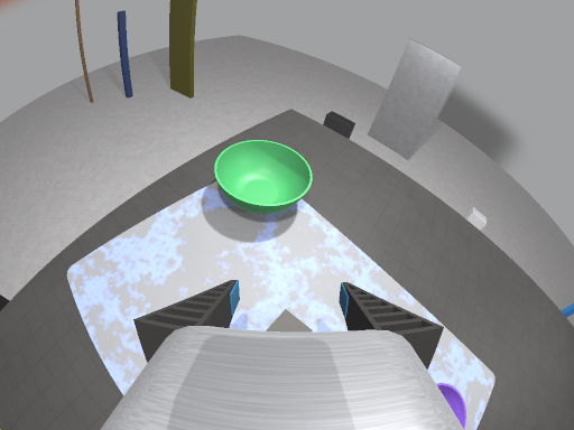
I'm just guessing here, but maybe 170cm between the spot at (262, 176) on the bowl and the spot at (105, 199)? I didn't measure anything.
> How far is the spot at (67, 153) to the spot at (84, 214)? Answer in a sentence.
The segment joining the spot at (67, 153) and the spot at (84, 214) has a length of 82.9cm.
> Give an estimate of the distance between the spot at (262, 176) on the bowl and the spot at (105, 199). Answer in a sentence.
Going straight from the spot at (262, 176) on the bowl to the spot at (105, 199) covers 141.4cm.
